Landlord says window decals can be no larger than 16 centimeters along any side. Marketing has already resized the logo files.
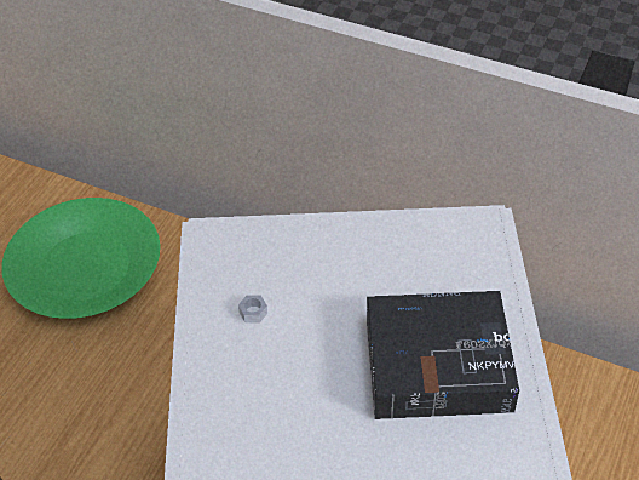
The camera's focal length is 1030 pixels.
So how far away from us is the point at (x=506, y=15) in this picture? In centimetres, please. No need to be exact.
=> 303
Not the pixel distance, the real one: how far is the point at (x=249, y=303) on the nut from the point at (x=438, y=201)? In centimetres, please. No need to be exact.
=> 49
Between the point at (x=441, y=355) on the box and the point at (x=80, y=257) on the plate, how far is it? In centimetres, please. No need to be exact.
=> 71
